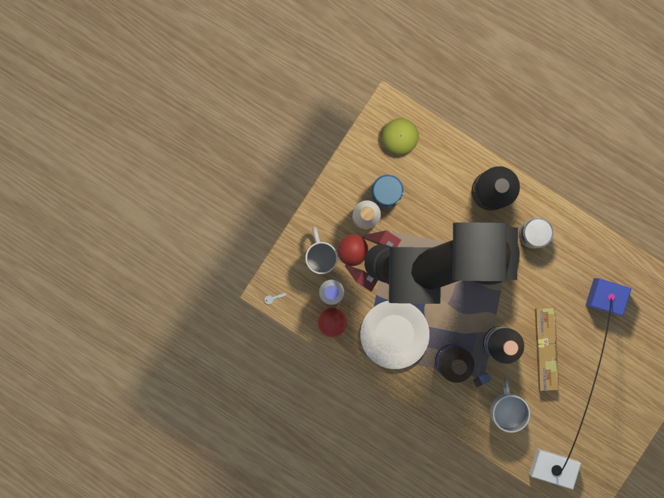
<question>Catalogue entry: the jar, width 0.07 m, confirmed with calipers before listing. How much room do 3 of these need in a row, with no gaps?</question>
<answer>That comes to 0.21 m.</answer>
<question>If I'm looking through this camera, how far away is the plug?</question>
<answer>The depth is 5.04 m.</answer>
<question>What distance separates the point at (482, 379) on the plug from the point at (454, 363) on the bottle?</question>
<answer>Straight line: 0.31 m.</answer>
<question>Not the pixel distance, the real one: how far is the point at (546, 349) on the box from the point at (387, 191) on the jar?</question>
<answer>Straight line: 0.51 m.</answer>
